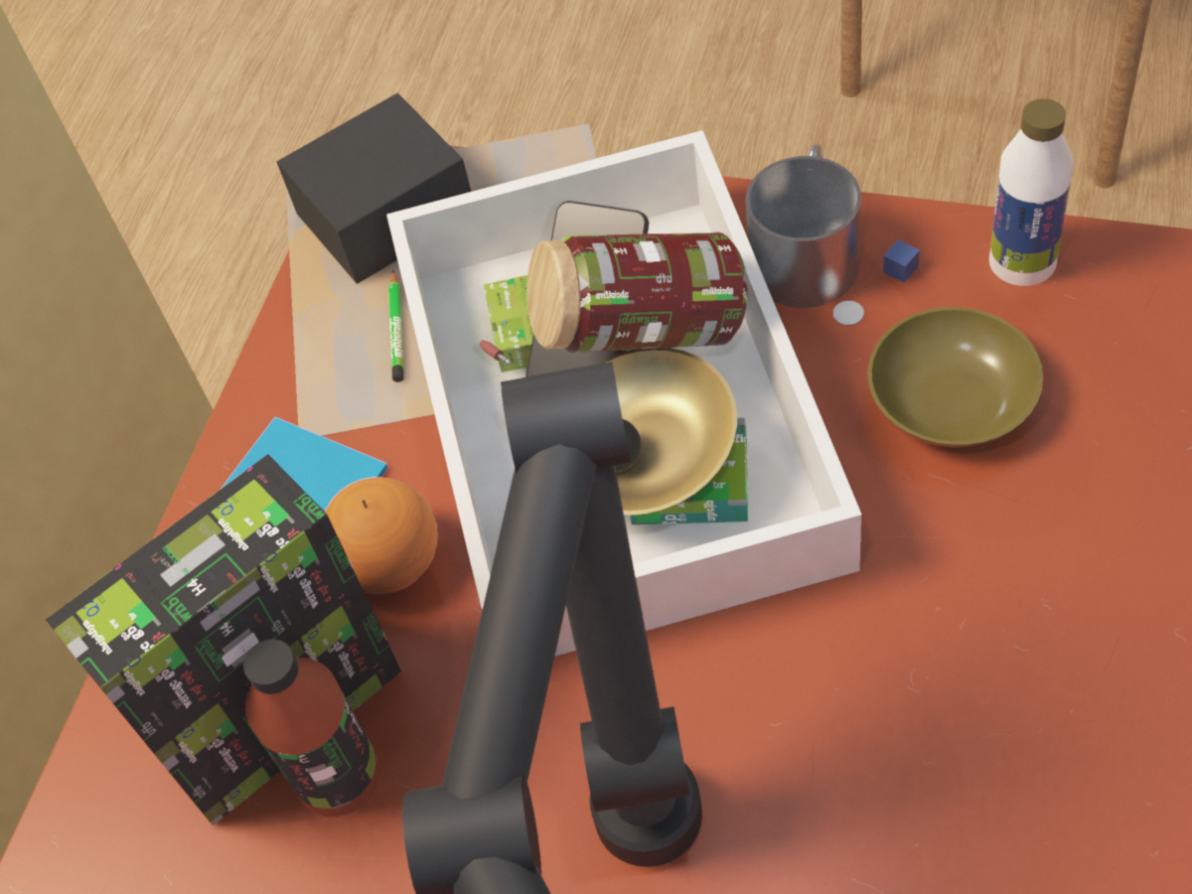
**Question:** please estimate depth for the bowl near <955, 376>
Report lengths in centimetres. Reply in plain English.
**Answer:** 124 cm or so.

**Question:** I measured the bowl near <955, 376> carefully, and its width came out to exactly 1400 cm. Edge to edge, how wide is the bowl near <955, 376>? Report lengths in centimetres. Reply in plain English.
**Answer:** 1400 cm can't be right. It looks like about 13 cm.

